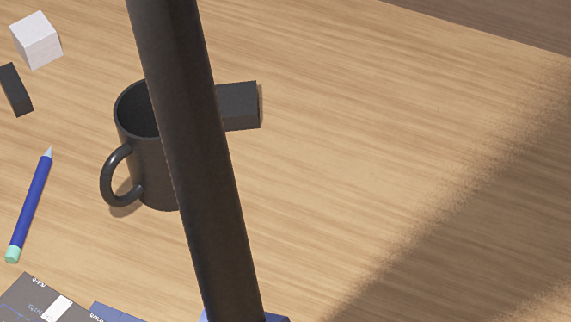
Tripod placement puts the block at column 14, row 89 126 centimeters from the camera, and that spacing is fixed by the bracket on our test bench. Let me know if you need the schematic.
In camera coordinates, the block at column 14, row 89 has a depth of 126 centimeters.
